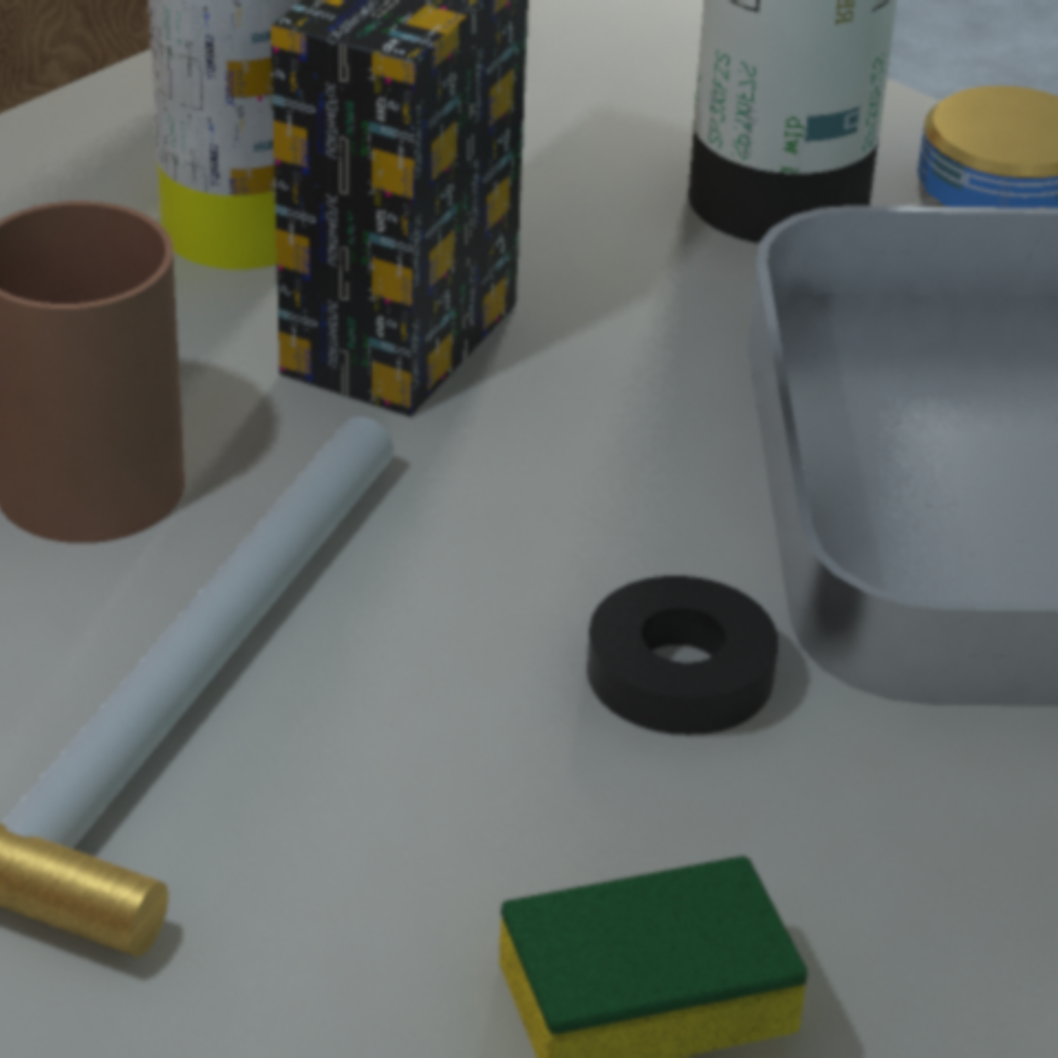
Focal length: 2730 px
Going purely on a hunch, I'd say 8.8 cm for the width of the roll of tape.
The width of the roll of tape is 7.1 cm.
